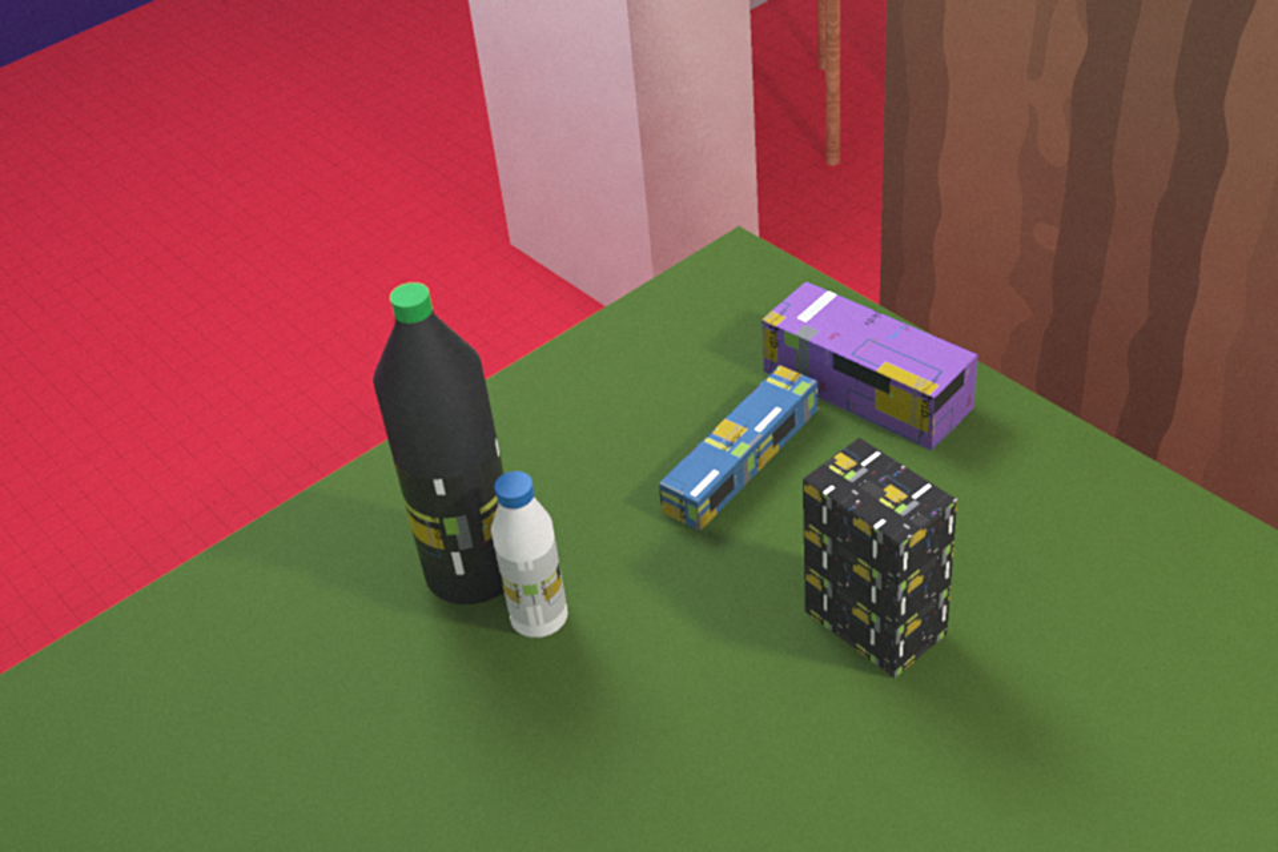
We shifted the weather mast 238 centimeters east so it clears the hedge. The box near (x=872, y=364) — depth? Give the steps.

Physical size ≈ 21.4 cm
Edge pixels: (767, 314), (969, 410)
Size in the image = √((969 − 767)² + (410 − 314)²) = 224 px
Focal length ≈ 1560 px
Distance = focal length × physical size ÷ size in the image = 1560 × 21.4 ÷ 224 = 149.0 cm
